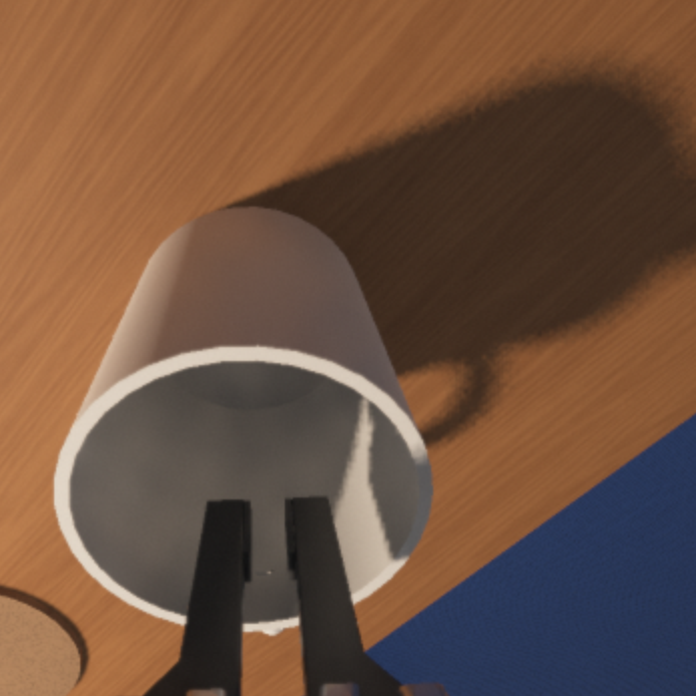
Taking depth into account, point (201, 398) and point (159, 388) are 0.8 inches apart.
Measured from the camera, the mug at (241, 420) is 8.5 inches away.
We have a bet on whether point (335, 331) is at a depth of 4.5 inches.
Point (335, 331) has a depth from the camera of 4.9 inches.
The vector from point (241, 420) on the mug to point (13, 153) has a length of 4.6 inches.
